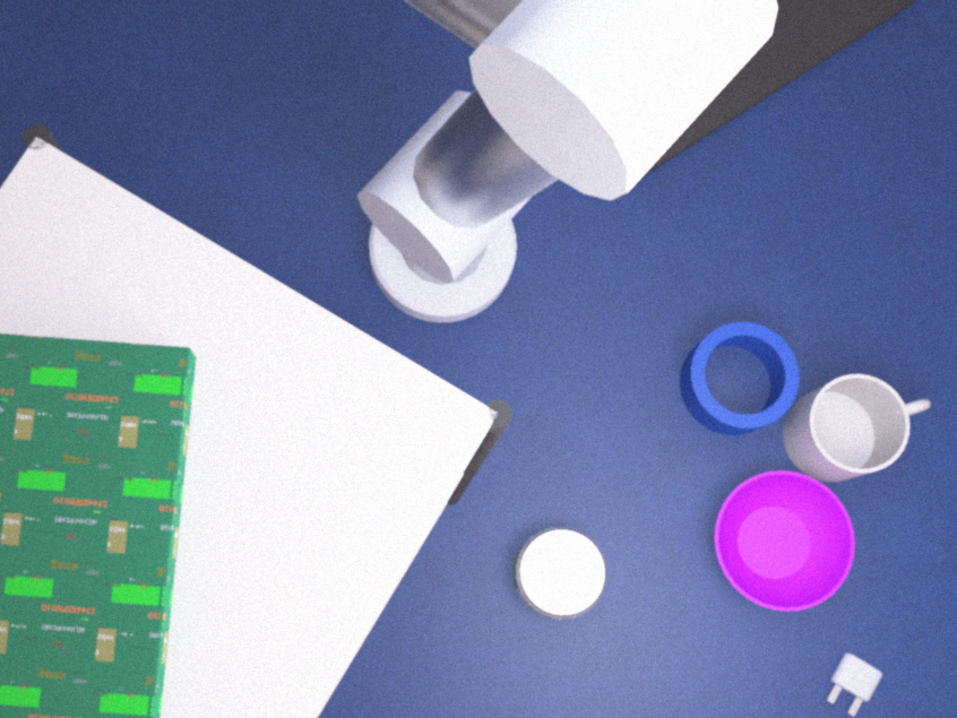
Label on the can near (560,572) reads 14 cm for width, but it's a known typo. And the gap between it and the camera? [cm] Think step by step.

Real span ≈ 8.6 cm
Endpoints: (514, 572), (606, 572)
Apparent span = 606 − 514 = 92 px
Focal length ≈ 1280 px
Depth = focal length × real span ÷ apparent span = 1280 × 8.6 ÷ 92 = 119.7 cm
